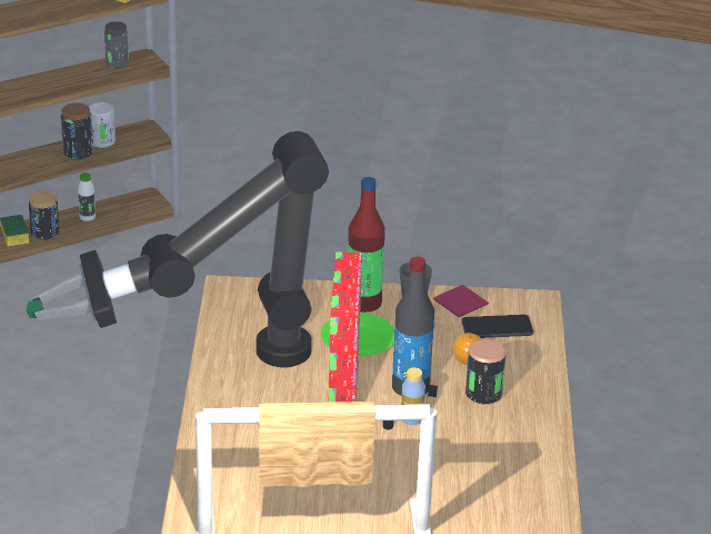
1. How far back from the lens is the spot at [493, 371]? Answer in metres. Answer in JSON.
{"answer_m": 3.86}
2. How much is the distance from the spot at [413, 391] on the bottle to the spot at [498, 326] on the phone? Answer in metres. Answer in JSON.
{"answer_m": 0.38}
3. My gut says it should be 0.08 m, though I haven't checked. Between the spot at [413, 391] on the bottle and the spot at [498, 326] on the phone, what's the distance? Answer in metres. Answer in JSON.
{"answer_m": 0.38}
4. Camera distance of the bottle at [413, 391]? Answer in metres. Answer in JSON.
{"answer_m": 3.8}
